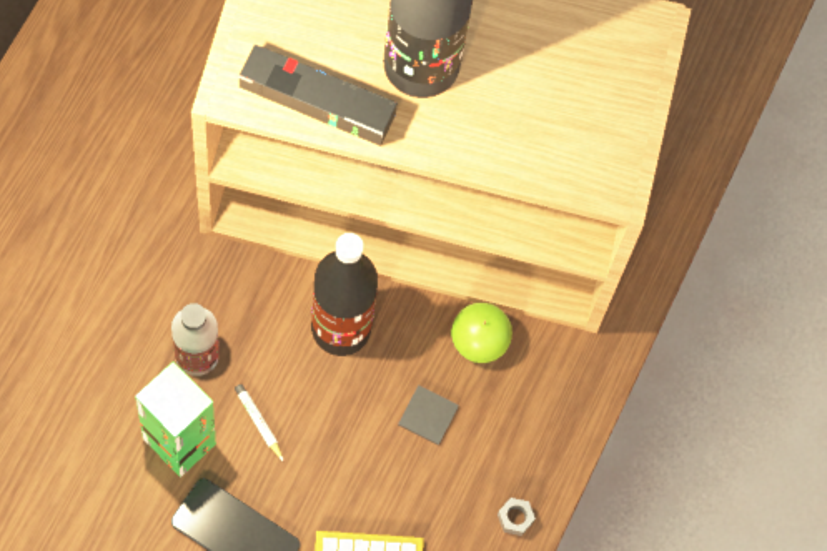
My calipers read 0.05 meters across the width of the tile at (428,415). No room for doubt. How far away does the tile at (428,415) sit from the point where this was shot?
2.59 meters

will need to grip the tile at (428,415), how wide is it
0.05 meters

